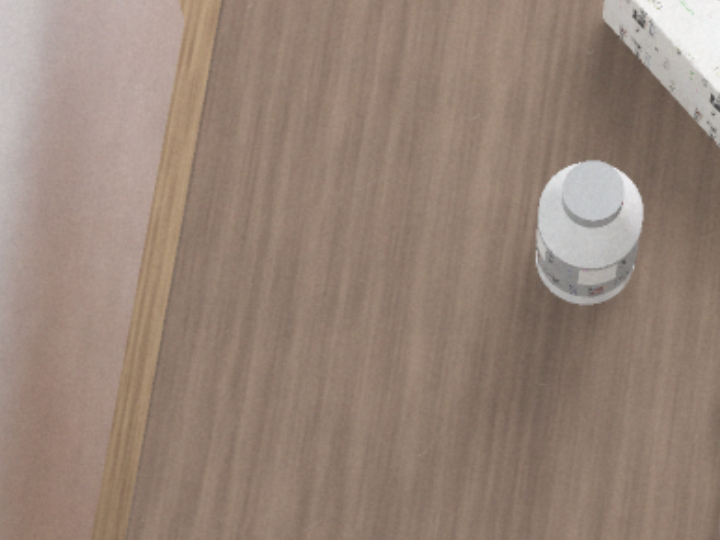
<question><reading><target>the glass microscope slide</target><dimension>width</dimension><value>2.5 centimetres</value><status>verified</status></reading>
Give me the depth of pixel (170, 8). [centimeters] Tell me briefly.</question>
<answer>Close to 227 centimetres.</answer>
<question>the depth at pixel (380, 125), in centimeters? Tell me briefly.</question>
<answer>Roughly 161 centimetres.</answer>
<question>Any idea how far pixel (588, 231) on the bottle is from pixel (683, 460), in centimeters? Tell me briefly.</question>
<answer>~14 centimetres</answer>
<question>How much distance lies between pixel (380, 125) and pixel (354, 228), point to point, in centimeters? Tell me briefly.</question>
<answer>roughly 6 centimetres</answer>
